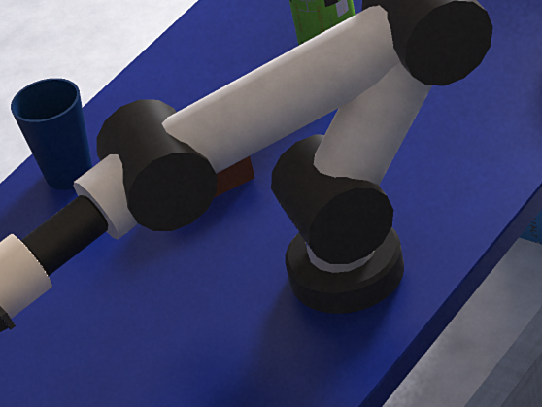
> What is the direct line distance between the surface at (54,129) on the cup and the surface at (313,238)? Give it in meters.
0.36
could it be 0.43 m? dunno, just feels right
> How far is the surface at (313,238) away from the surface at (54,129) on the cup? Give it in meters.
0.36
